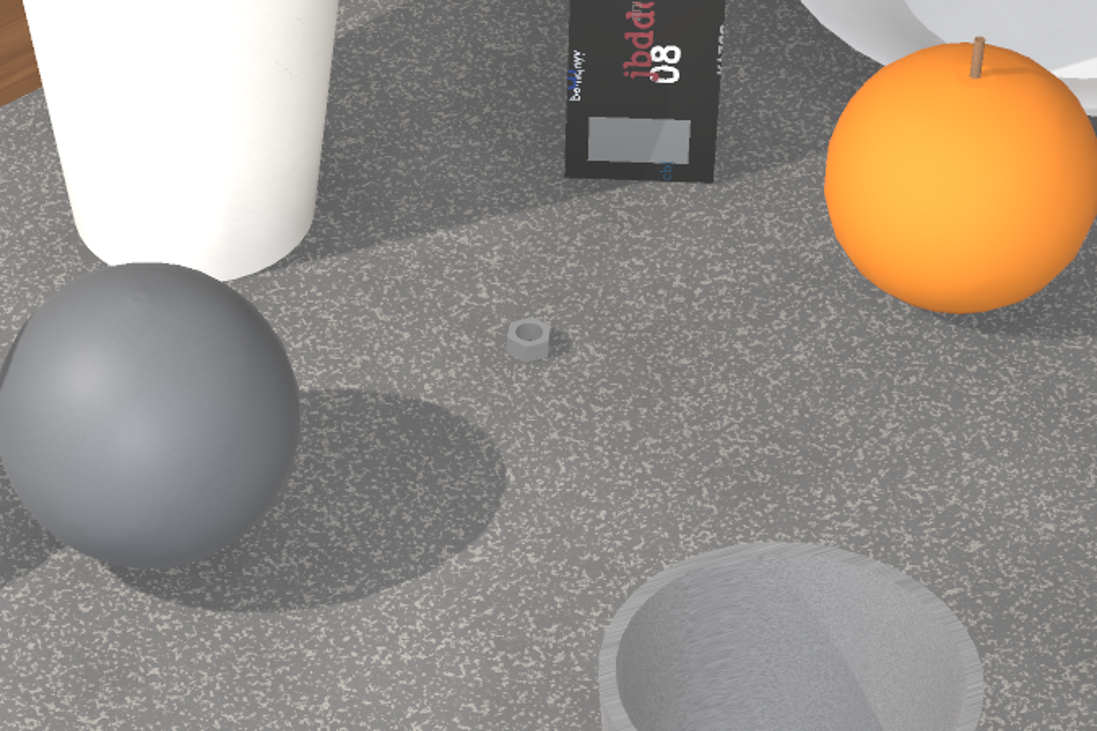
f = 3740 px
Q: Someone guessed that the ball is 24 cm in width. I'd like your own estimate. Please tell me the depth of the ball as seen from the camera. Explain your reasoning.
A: Actual size ≈ 6.5 cm
Opposite edges: (4, 462), (291, 367)
Size in pixels = sqrt((291 - 4)^2 + (462 - 367)^2) = 302 px
Depth = focal length * actual size / size in pixels = 3740 * 6.5 / 302 = 80.5 cm
